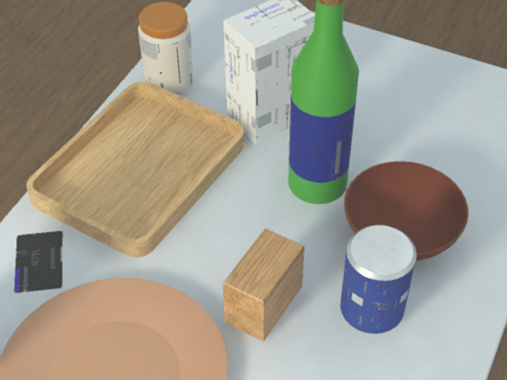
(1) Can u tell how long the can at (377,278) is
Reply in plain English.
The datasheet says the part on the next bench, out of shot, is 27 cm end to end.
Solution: The longest visible dimension of the can at (377,278) is 12.4 cm.
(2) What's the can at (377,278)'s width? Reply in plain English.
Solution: The true width of the can at (377,278) is 7.1 cm.
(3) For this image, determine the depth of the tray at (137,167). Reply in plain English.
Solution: The camera sees the tray at (137,167) at a depth of 115.5 cm.
